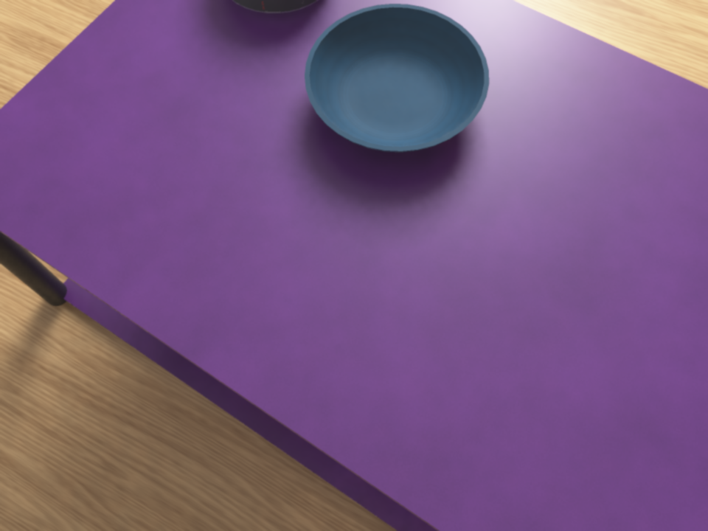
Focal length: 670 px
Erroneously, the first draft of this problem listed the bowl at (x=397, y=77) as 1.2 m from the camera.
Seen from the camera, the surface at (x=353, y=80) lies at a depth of 0.42 m.
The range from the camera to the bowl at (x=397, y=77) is 0.42 m.
